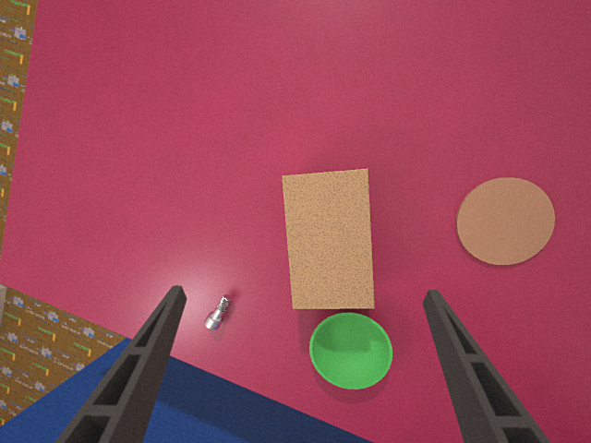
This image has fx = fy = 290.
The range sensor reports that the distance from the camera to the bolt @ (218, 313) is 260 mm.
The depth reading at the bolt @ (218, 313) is 260 mm.
